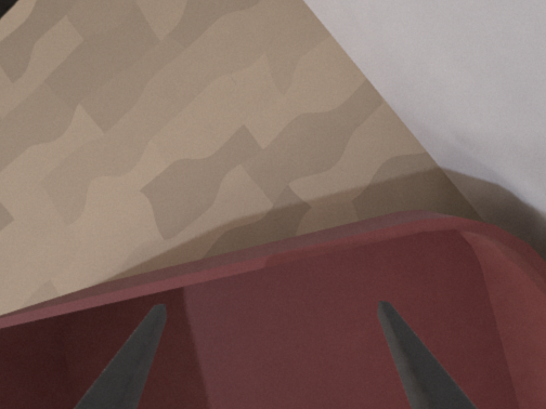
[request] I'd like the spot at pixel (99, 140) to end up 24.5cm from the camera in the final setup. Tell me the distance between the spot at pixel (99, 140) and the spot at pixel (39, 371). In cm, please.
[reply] 14cm
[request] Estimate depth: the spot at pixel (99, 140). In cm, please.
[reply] 26.1cm
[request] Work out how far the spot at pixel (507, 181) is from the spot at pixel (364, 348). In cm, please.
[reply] 12.4cm
